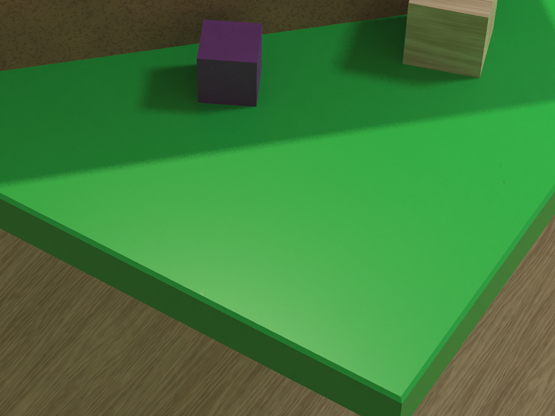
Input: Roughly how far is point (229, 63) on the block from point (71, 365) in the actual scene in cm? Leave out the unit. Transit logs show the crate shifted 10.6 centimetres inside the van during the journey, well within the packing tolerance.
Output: 80.1
